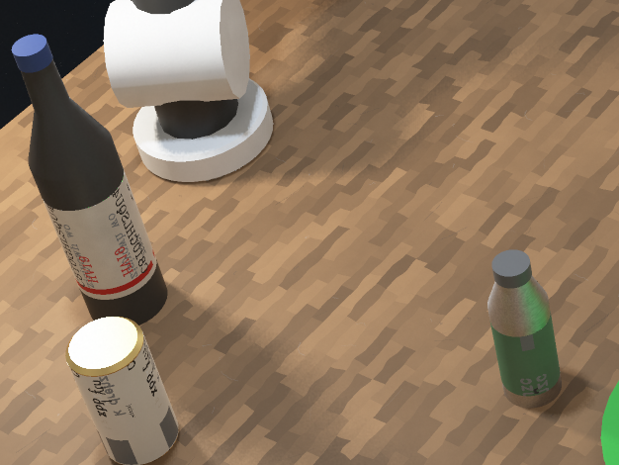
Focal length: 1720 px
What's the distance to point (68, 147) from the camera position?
The depth is 1.46 meters.
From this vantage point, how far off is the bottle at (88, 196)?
Approximately 1.48 meters.
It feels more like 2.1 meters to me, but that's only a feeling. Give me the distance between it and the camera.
The camera is 1.48 meters from the bottle at (88, 196).
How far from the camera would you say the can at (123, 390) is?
Its depth is about 1.39 meters.
